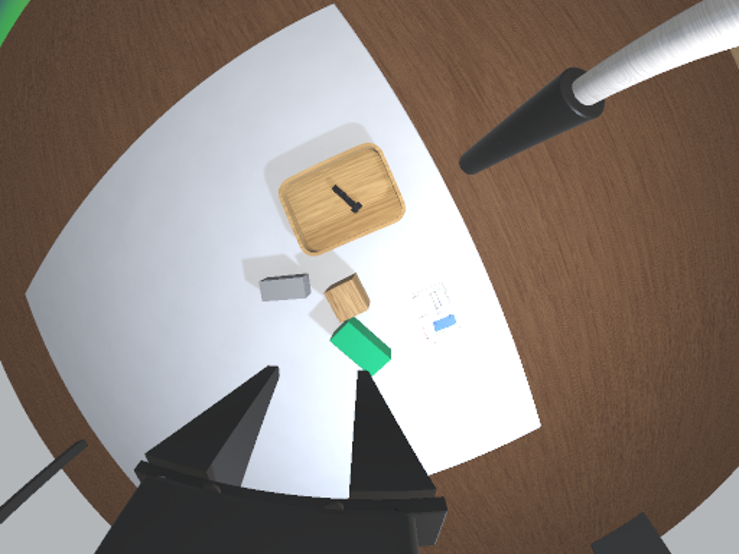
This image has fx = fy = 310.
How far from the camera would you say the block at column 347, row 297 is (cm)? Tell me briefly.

Its depth is about 40.4 centimetres.

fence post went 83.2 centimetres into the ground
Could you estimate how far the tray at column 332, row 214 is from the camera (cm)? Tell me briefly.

Looks like 42.8 centimetres.

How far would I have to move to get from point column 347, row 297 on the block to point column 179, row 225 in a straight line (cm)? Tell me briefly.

Close to 31.1 centimetres.

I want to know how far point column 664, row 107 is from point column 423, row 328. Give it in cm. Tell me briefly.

181.2 centimetres

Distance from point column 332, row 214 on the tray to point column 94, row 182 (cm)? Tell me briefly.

I'd say 174 centimetres.

